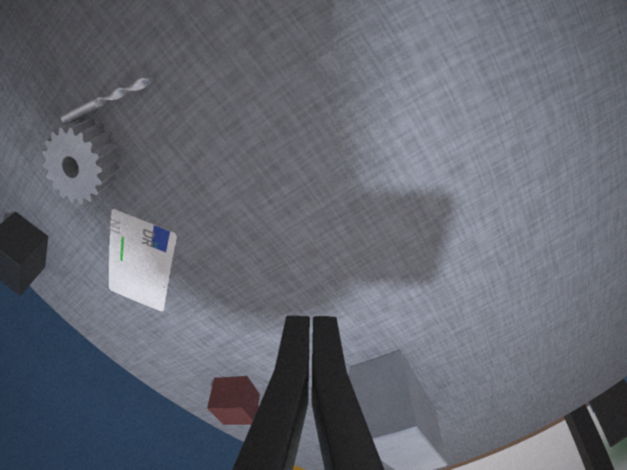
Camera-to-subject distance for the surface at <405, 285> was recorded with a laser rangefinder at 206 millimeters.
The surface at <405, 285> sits 206 millimeters from the camera.
